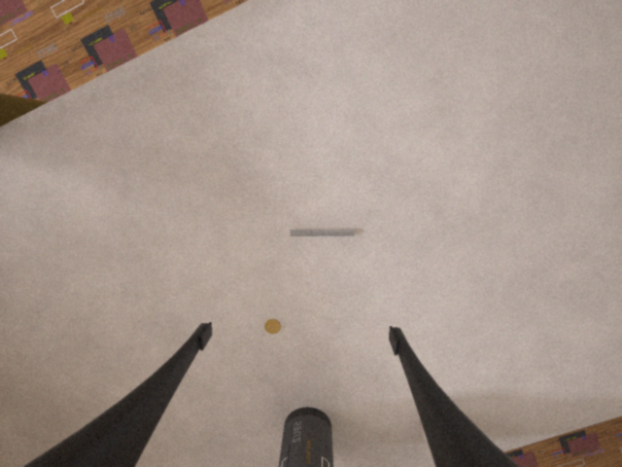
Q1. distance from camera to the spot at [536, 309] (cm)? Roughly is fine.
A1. The distance between the lens and the spot at [536, 309] is 43 cm.

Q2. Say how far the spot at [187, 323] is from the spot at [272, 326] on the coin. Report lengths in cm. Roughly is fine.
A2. The distance from the spot at [272, 326] on the coin to the spot at [187, 323] is 12 cm.

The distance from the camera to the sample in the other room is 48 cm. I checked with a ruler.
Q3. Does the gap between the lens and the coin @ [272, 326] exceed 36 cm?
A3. Yes

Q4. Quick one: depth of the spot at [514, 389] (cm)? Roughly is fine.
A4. Relative to the camera, the spot at [514, 389] sits at a depth of 46 cm.

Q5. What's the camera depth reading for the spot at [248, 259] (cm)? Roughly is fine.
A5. The distance from the camera to the spot at [248, 259] is 43 cm.

